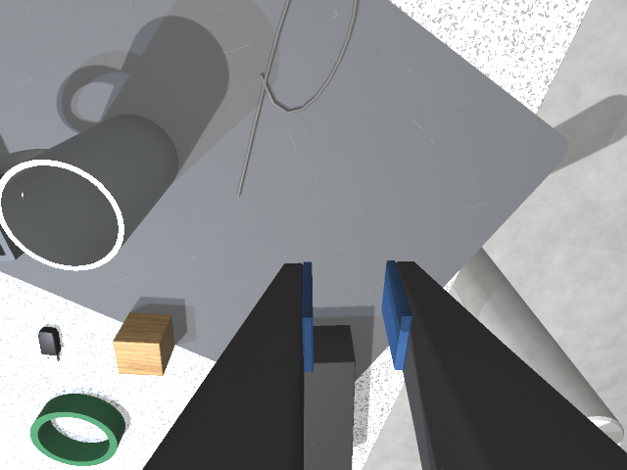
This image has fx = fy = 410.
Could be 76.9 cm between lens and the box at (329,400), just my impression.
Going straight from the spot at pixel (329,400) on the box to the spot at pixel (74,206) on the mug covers 27.6 cm.
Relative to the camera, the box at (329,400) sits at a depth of 39 cm.
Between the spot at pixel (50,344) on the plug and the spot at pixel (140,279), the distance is 12.1 cm.
